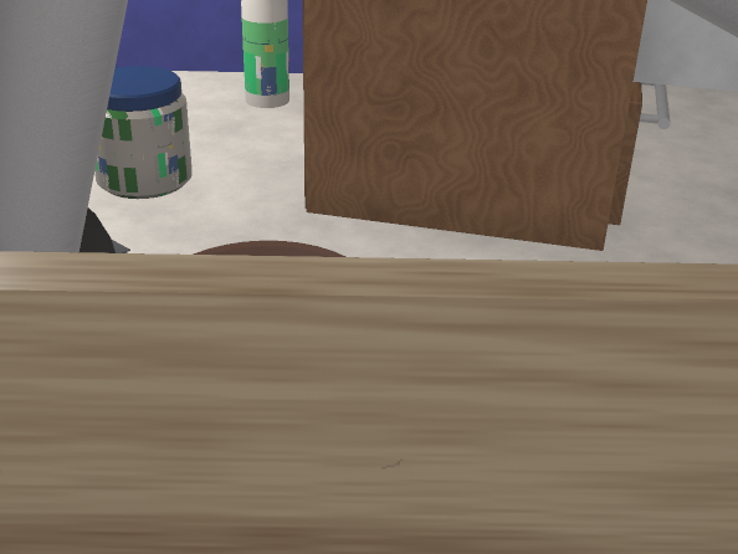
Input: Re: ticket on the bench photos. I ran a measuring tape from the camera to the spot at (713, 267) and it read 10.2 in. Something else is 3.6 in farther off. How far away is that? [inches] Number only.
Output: 13.8
